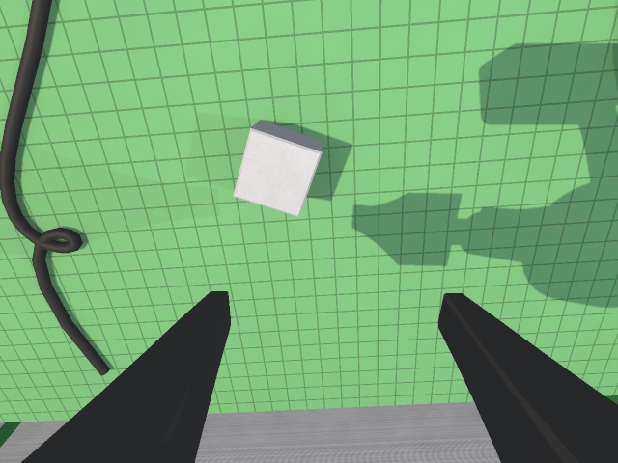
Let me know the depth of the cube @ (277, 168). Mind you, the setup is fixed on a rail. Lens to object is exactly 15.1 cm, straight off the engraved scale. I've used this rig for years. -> 15.1 cm
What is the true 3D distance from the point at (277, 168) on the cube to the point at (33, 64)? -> 12.4 cm
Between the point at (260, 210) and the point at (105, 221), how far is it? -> 8.8 cm
